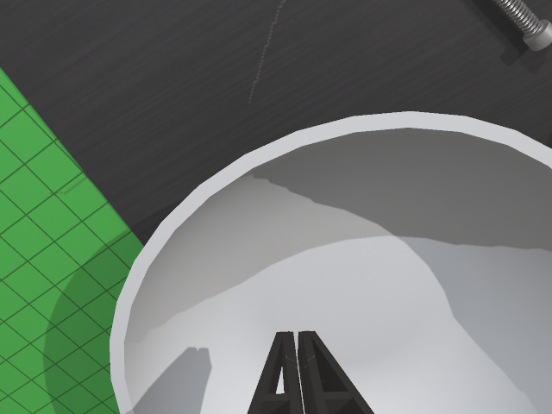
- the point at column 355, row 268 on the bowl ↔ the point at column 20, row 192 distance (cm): 8.8
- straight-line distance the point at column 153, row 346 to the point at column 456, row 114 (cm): 9.3
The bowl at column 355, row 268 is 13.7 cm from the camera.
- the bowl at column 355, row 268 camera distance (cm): 13.7
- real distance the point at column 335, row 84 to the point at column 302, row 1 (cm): 2
